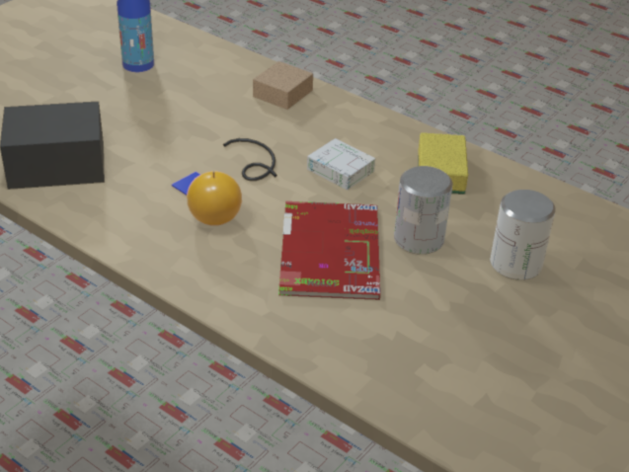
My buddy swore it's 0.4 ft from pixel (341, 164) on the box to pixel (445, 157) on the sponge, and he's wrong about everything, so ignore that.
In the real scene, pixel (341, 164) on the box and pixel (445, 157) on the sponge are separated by 0.5 ft, point to point.
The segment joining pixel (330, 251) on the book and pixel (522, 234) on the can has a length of 0.9 ft.
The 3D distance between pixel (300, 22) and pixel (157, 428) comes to 6.1 ft.
